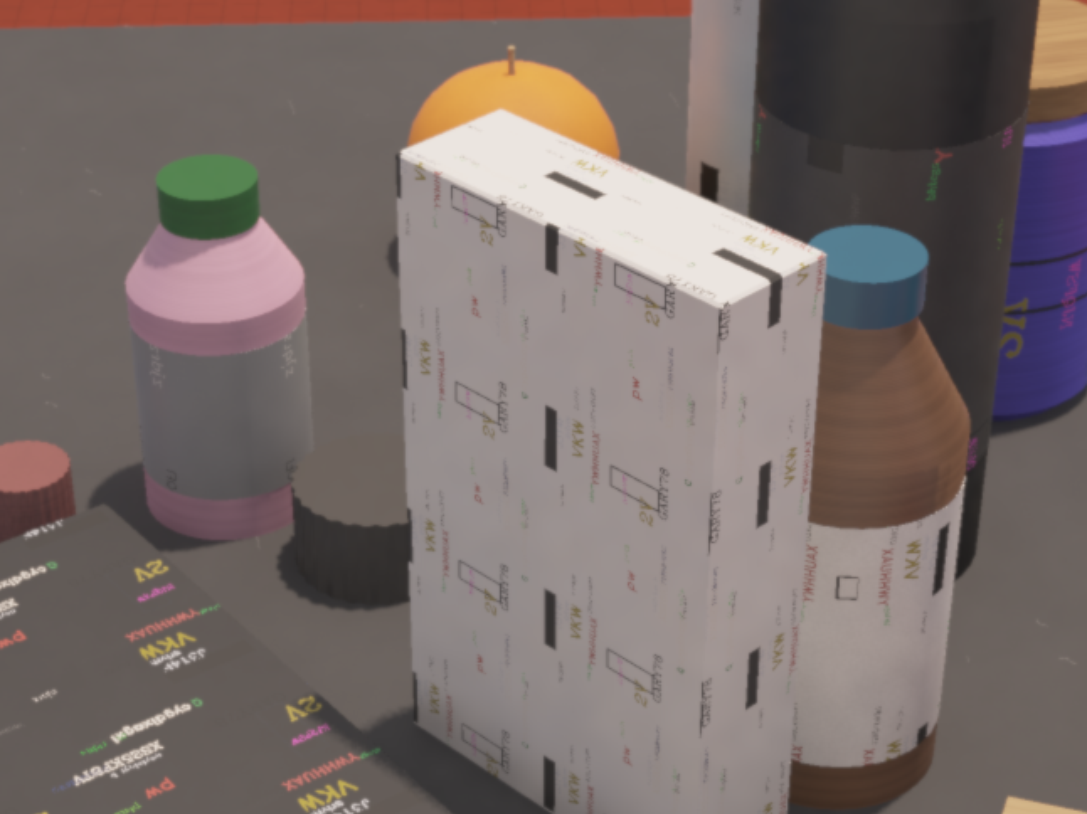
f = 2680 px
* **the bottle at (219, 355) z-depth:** 0.795 m
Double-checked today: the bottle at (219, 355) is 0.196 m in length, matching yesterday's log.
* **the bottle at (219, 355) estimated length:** 0.196 m
